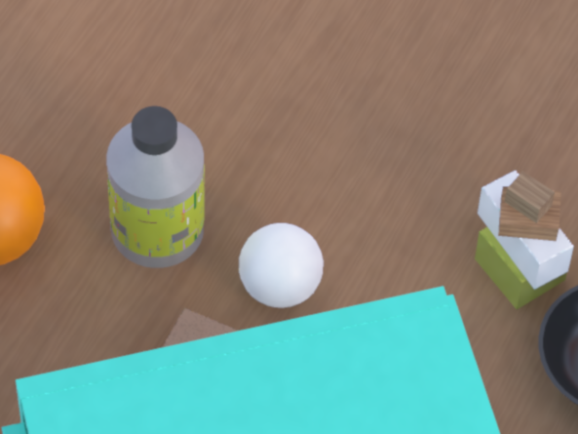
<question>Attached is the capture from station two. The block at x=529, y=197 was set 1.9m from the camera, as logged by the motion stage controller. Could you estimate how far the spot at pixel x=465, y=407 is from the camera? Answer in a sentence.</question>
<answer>The depth is 1.45m.</answer>
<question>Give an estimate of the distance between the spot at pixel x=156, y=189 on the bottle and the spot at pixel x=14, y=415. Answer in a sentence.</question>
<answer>It comes to 0.19m.</answer>
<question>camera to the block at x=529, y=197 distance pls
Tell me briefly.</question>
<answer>Depth: 1.9m.</answer>
